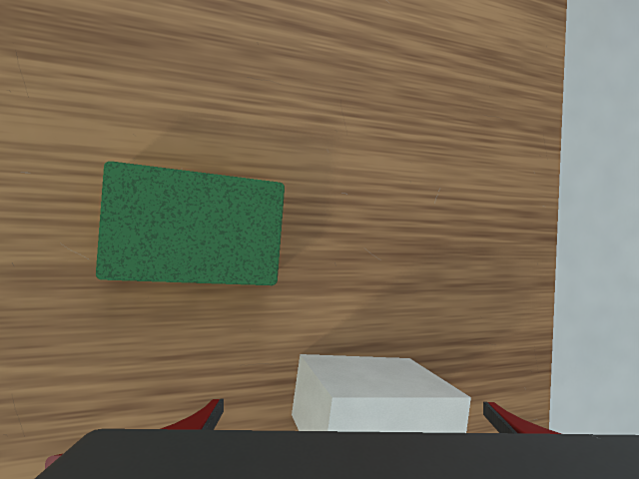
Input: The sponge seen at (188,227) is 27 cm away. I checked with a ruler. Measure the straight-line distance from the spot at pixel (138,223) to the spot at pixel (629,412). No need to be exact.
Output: 241 cm
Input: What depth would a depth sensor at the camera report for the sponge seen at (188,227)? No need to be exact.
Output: Using the given value, 27 cm.
